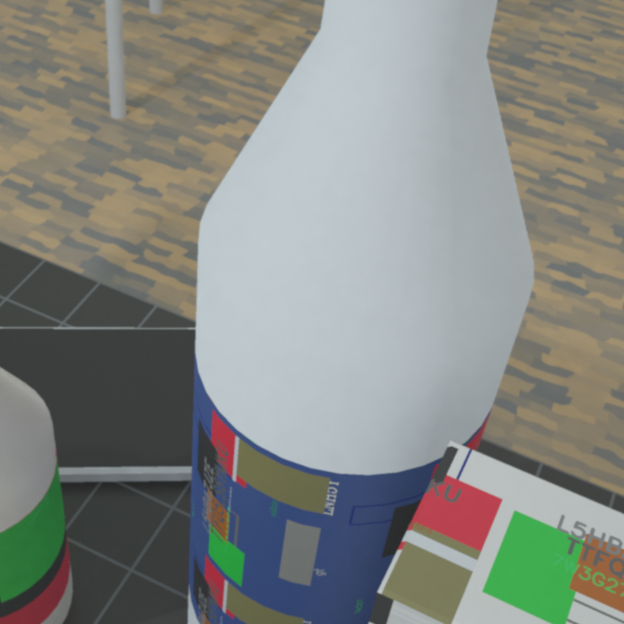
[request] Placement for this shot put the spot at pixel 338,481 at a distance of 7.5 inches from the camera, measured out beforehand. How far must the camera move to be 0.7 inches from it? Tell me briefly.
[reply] That comes to 6.8 inches.
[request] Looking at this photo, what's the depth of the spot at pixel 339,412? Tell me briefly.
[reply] It's 7 inches away.
